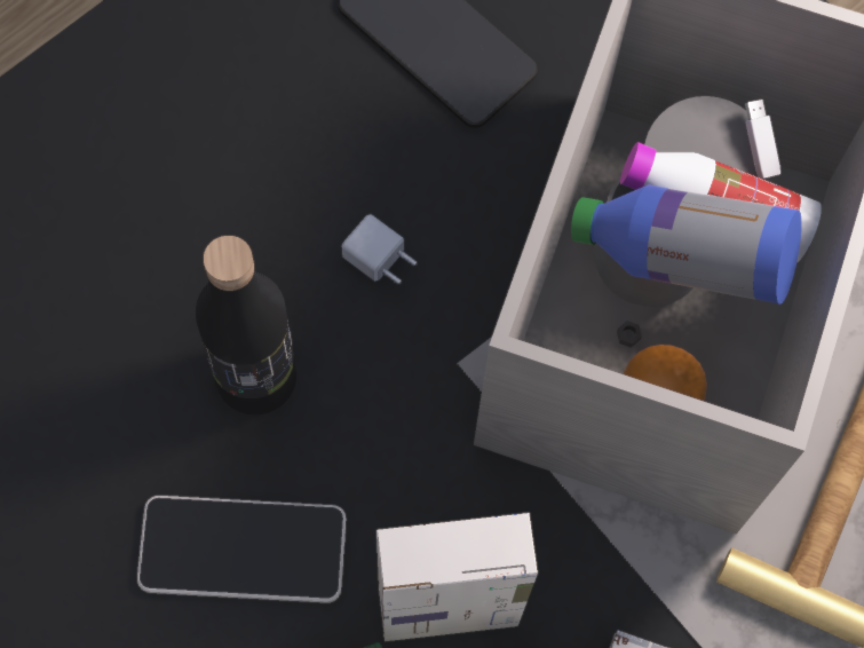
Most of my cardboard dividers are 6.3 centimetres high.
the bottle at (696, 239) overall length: 14.8 centimetres
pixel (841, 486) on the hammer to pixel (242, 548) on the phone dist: 42.9 centimetres
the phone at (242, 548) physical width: 6.9 centimetres
